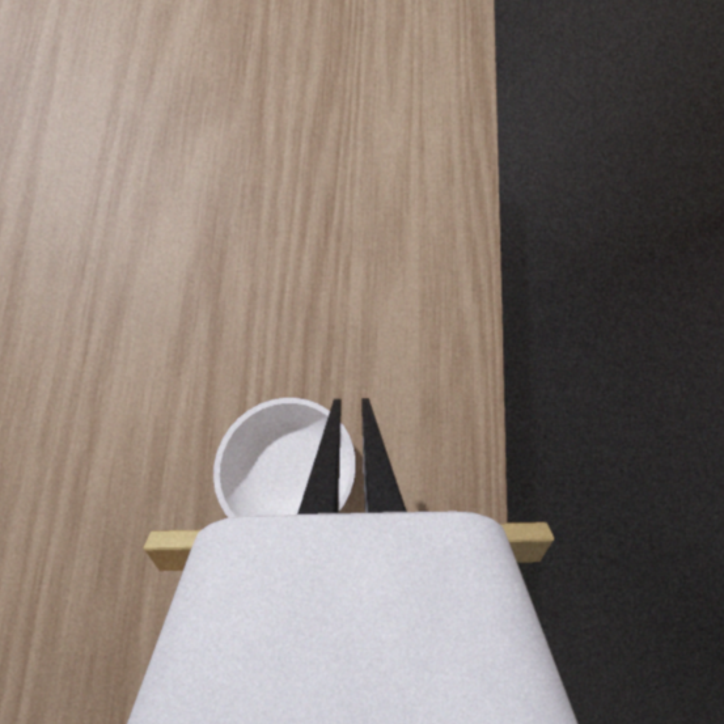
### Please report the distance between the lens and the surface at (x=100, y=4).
24.1 centimeters

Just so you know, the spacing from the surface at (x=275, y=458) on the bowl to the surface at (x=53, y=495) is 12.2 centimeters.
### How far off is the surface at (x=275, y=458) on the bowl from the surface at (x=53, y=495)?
12.2 centimeters

